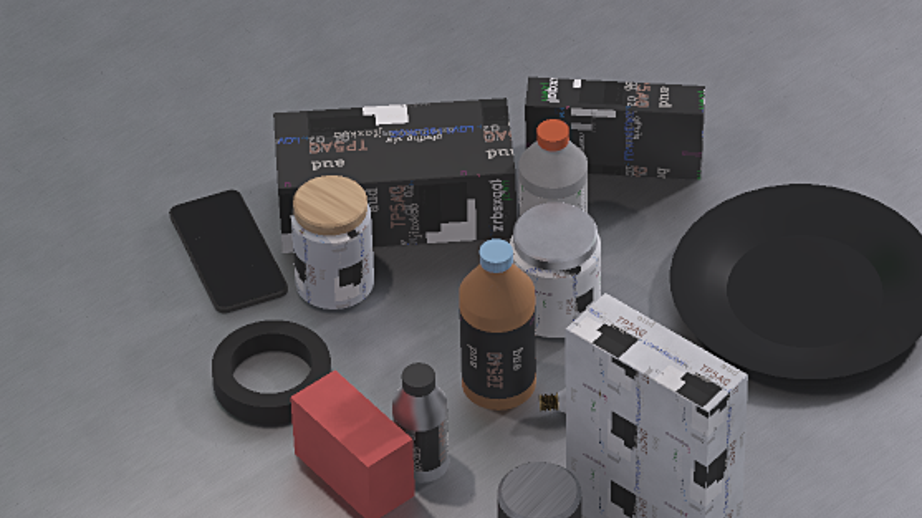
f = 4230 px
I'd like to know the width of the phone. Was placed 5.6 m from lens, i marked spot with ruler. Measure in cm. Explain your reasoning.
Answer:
Distance from the camera = 560.0 cm (given)
Edges: (194, 267), (261, 234)
Span in pixels = sqrt((261 - 194)^2 + (267 - 234)^2) = 75 px
Real span = distance from the camera * span in pixels / focal length = 560.0 * 75 / 4230 = 9.9 cm
